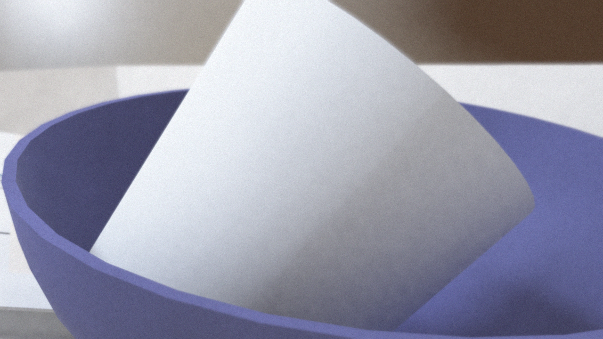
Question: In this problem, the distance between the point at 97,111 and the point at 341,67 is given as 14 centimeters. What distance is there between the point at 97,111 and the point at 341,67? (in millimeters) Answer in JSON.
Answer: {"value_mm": 140}

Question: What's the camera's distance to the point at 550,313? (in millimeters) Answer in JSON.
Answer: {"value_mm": 269}

